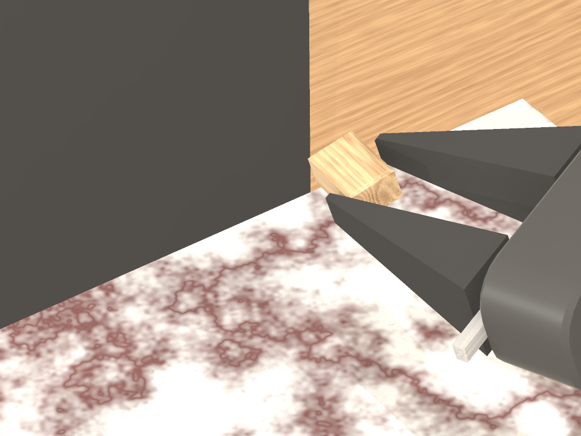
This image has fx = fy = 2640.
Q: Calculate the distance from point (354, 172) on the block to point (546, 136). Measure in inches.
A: 3 inches
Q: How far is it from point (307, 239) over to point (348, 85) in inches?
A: 55 inches
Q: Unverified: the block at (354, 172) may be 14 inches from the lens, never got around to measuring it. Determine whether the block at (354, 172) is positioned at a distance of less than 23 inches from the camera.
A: No
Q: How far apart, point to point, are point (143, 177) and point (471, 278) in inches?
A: 29 inches
